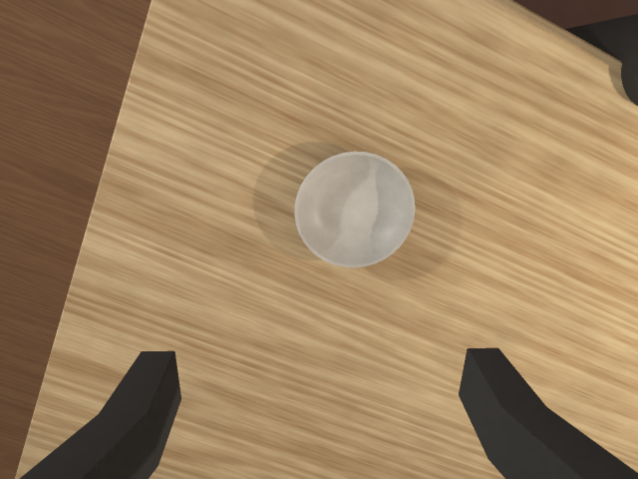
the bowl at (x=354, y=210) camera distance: 16.9 inches
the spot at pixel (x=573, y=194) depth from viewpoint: 17 inches
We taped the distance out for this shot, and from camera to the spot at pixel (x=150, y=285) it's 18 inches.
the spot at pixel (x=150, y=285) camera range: 18 inches
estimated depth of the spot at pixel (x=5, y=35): 46.9 inches
